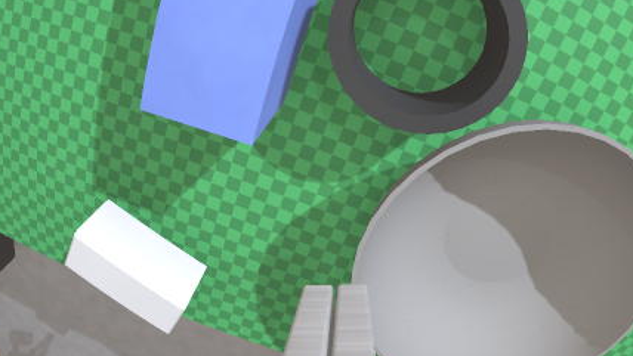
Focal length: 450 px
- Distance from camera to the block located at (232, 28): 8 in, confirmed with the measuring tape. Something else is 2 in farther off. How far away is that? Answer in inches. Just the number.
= 10
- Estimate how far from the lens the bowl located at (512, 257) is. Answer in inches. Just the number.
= 13
